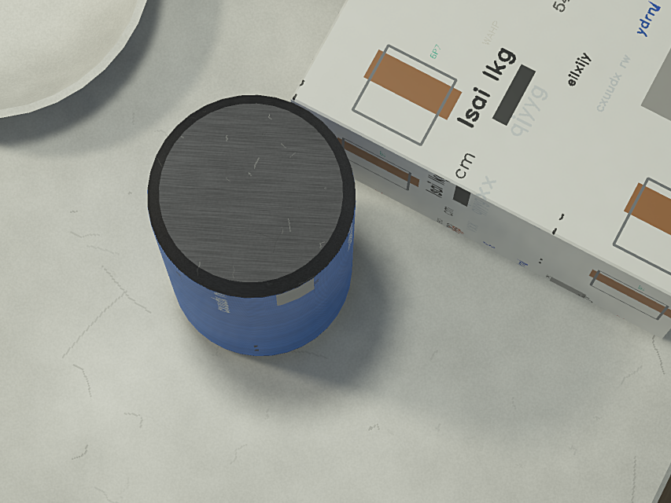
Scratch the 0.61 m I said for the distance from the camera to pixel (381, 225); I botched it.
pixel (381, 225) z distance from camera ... 0.832 m
